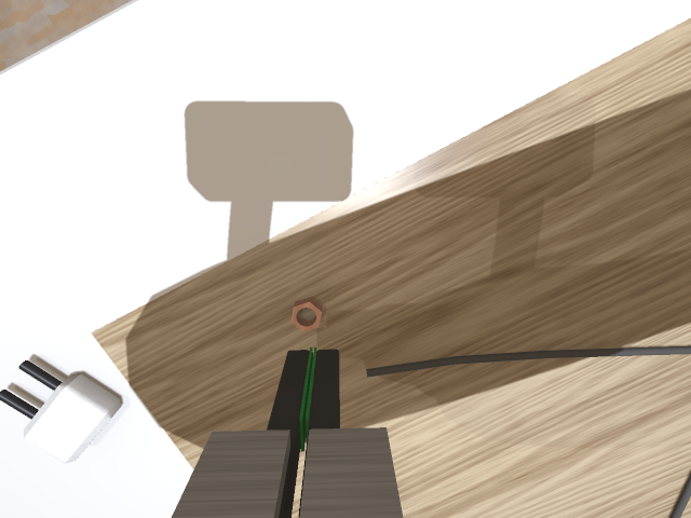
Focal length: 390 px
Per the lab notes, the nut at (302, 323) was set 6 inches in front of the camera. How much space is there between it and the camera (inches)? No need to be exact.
6 inches
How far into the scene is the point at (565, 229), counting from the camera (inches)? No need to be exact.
6 inches
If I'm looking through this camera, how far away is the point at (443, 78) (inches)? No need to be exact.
5 inches
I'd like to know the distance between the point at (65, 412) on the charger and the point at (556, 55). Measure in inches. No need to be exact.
9 inches
